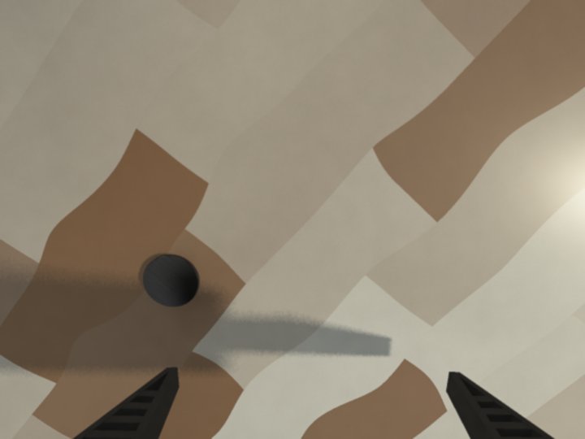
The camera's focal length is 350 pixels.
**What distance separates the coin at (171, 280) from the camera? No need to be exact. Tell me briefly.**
Depth: 13 cm.

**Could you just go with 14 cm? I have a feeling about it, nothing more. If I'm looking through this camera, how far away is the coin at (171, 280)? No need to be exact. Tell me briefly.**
The coin at (171, 280) sits about 13 cm away.

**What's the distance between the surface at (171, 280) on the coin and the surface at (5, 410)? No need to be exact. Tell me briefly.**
Just about 9 cm.

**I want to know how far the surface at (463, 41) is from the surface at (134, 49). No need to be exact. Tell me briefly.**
approx 10 cm

